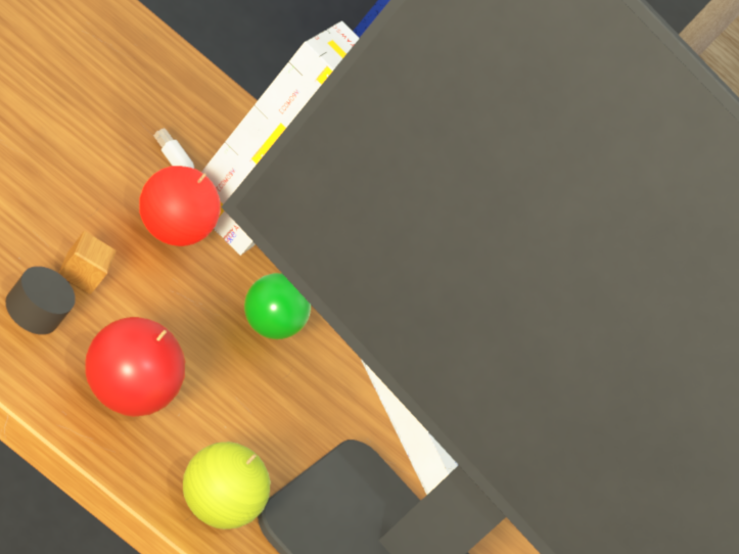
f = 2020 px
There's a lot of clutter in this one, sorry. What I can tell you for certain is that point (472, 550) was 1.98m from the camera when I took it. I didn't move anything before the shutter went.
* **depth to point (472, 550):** 1.98m
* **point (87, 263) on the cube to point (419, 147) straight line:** 0.35m
